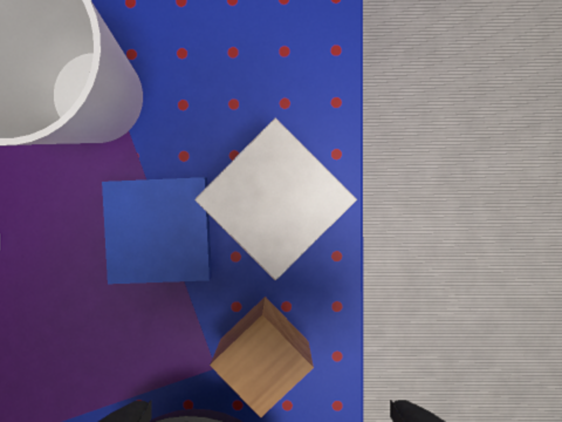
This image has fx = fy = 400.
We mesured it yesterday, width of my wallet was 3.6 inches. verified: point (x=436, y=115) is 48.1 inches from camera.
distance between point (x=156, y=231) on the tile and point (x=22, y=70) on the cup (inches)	5.2
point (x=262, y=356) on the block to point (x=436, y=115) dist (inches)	45
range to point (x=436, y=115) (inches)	48.1
